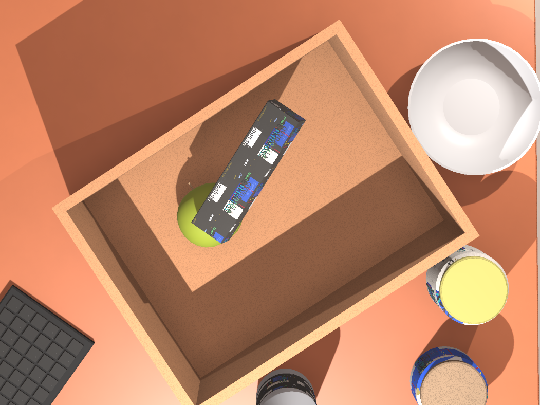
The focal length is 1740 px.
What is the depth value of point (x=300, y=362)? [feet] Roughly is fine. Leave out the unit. 7
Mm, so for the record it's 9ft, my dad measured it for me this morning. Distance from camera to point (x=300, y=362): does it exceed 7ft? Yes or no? yes
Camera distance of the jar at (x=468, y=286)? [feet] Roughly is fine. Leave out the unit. 8
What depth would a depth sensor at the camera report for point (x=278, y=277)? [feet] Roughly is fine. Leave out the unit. 9
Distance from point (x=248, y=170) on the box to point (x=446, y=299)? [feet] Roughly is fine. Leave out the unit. 1
